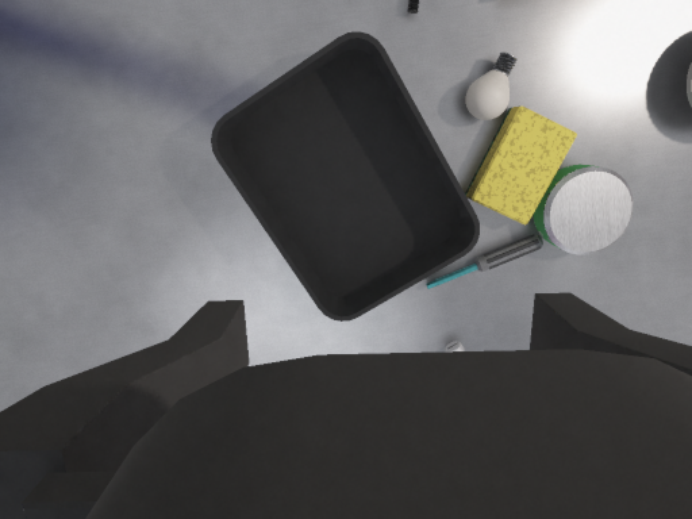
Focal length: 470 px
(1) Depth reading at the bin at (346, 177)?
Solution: 18.1in from the camera.
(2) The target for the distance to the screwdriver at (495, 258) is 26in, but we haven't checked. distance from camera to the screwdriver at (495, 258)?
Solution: 18.5in from the camera.
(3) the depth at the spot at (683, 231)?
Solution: Somewhere near 18.9in.
